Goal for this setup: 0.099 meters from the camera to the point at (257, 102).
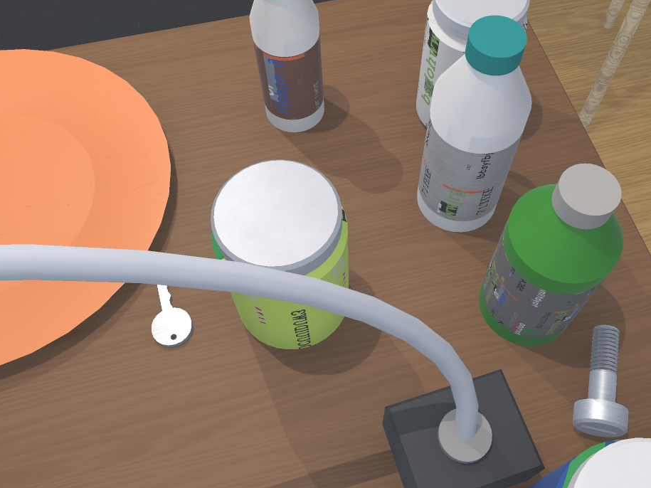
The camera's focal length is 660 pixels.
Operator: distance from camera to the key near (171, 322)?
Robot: 0.431 meters.
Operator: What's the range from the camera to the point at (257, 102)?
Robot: 0.521 meters.
